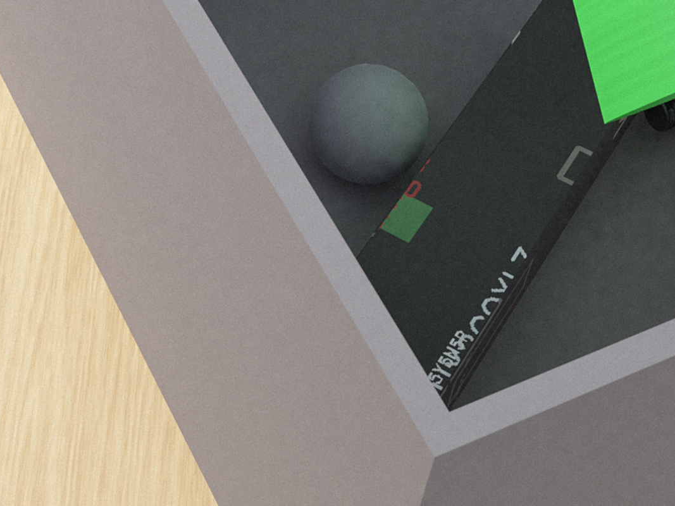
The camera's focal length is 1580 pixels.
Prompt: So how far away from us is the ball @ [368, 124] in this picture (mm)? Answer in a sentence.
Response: The ball @ [368, 124] has a depth from the camera of 503 mm.

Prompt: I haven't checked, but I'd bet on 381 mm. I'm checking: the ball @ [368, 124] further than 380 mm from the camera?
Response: yes

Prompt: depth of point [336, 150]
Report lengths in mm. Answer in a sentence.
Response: The z-distance from the camera to point [336, 150] is 509 mm.

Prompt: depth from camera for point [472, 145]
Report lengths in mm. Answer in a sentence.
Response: The distance between the lens and point [472, 145] is 502 mm.

